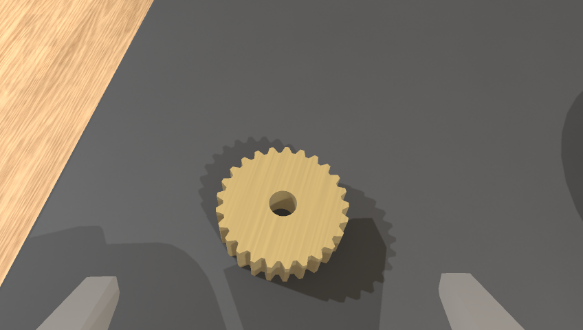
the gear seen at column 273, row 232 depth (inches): 4.9
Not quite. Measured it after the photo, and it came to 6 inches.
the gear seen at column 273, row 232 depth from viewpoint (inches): 6
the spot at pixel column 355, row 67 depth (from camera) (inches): 8.4
